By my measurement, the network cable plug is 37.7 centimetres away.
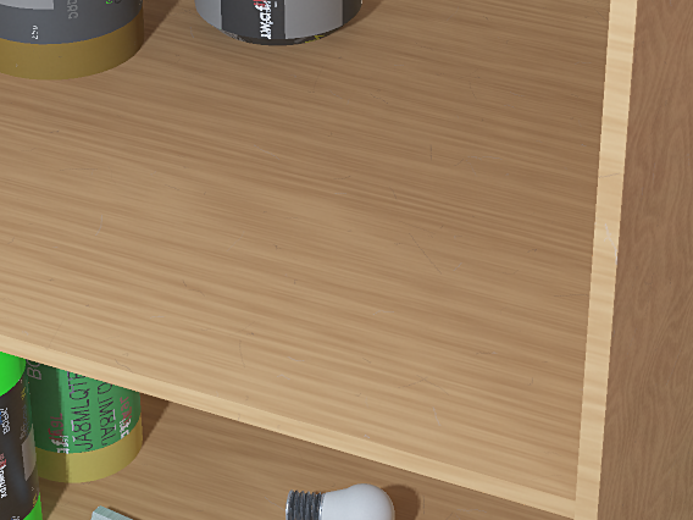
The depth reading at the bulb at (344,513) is 78.9 centimetres.
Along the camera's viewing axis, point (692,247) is 60.6 centimetres out.
